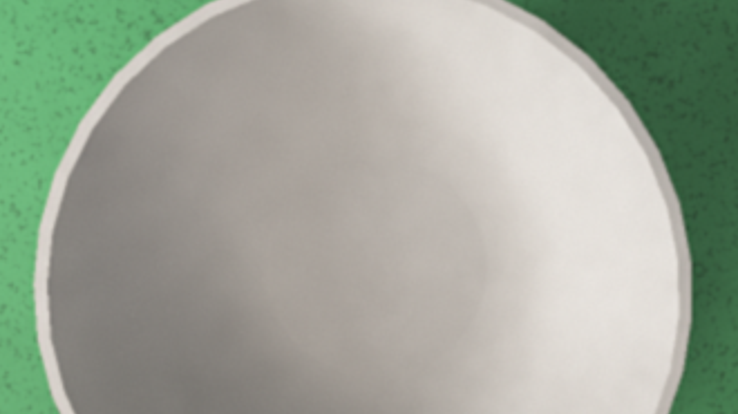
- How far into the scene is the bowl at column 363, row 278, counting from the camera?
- 9.4 inches
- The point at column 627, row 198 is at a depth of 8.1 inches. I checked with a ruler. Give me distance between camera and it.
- 8.1 inches
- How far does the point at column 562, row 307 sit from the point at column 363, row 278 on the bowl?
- 2.2 inches
